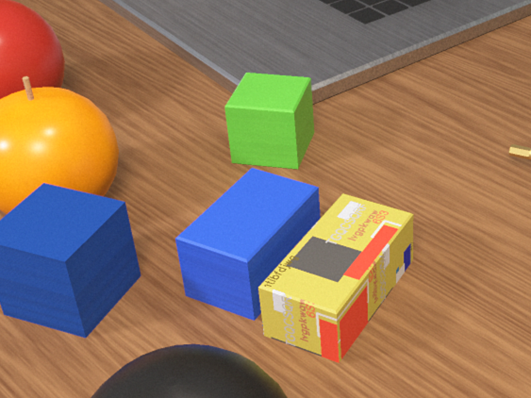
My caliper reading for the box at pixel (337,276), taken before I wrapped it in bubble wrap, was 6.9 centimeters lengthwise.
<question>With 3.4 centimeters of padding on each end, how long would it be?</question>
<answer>13.7 centimeters</answer>
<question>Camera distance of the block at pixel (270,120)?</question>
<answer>42.7 centimeters</answer>
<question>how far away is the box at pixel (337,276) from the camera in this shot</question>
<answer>33.9 centimeters</answer>
